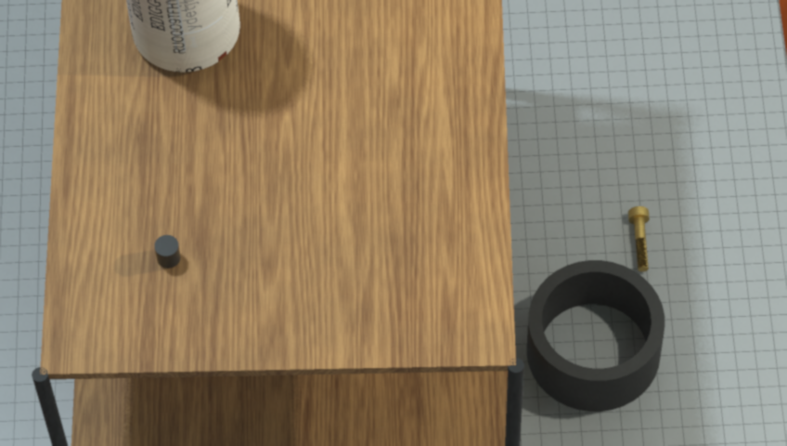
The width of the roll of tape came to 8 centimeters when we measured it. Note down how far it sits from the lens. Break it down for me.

Physical size: about 8.0 cm, as given
Edge pixels: (527, 335), (663, 335)
Apparent size = 663 - 527 = 136 px
Focal length: about 2770 px
Depth = focal length * physical size / apparent size = 2770 * 8.0 / 136 = 162.9 cm
